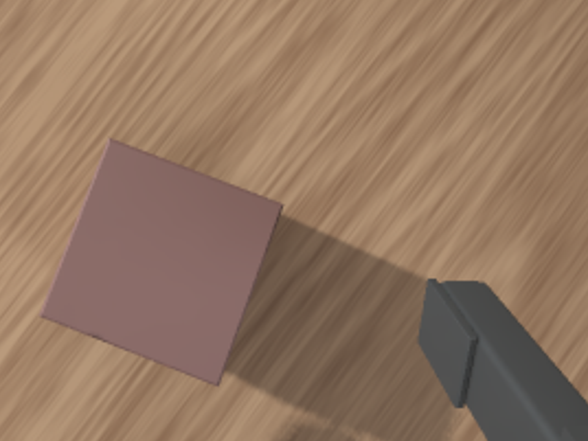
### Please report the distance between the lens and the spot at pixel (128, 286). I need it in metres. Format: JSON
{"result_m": 0.14}

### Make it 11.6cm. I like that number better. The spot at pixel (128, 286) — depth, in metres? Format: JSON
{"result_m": 0.14}

